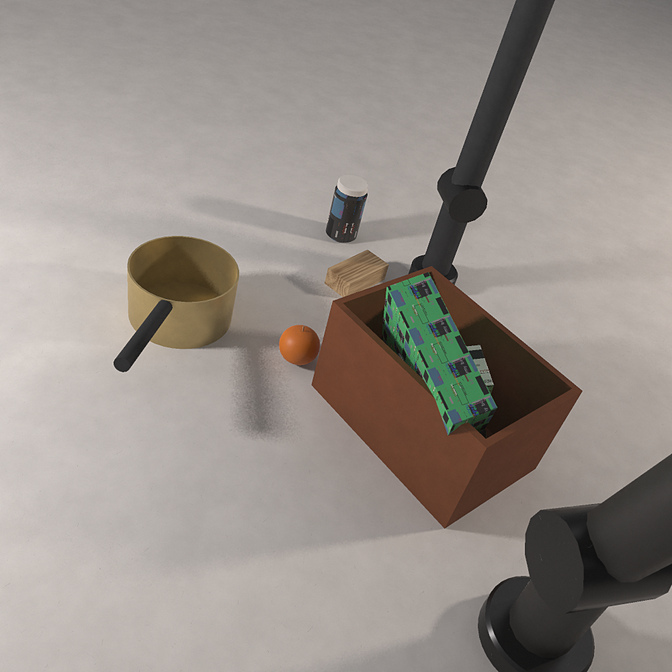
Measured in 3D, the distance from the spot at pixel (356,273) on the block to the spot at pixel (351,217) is 14.2 centimeters.
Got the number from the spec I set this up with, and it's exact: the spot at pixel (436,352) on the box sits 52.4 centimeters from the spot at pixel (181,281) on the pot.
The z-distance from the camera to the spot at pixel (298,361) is 113.3 centimeters.
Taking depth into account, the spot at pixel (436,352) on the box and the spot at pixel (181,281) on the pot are 52.4 centimeters apart.
